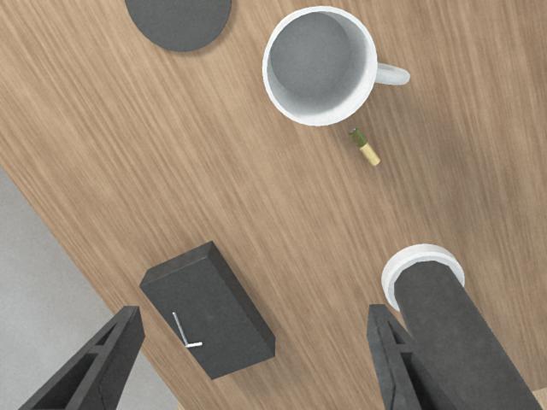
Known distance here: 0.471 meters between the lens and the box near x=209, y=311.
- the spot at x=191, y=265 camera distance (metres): 0.445
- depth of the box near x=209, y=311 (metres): 0.471
